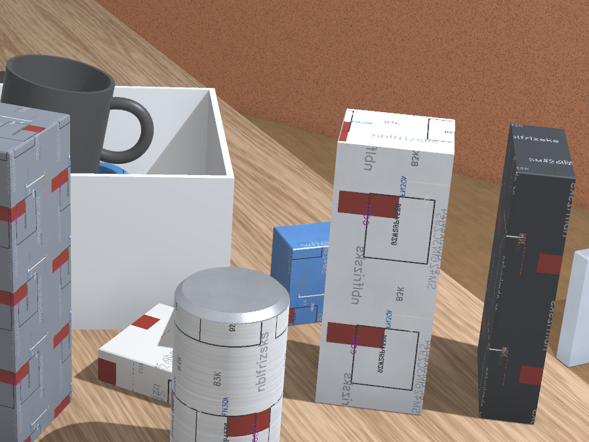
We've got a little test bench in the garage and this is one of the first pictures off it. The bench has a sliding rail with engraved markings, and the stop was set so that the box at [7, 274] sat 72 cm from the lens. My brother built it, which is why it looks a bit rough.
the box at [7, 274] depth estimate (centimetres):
72
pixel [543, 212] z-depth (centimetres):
78
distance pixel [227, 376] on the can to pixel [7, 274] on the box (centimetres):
14
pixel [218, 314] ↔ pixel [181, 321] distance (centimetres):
3
